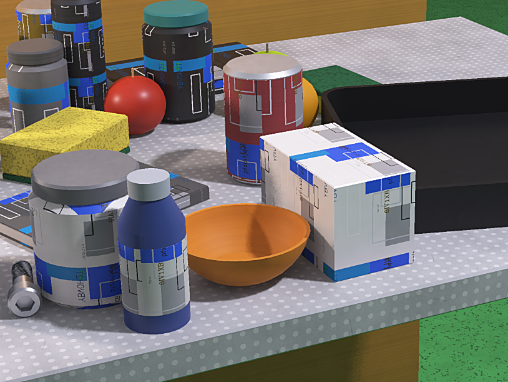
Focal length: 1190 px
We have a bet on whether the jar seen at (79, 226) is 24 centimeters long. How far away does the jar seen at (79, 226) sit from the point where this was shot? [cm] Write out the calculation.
Real size: about 12.3 cm
Endpoints: (67, 307), (87, 149)
Apparent size = sqrt((87 - 67)^2 + (307 - 149)^2) = 159 px
Distance = focal length * real size / apparent size = 1190 * 12.3 / 159 = 92.1 cm
